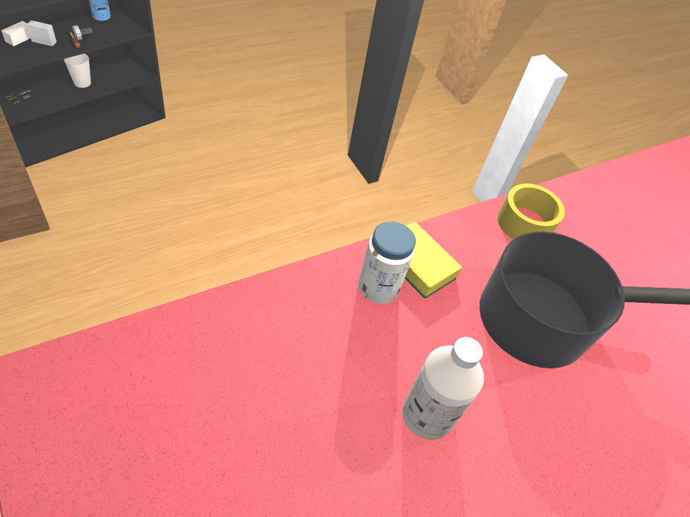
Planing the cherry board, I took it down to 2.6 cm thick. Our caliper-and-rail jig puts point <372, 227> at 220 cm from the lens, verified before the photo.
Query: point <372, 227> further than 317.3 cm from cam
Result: No.
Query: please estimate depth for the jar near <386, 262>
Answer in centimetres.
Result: Around 73.7 cm.
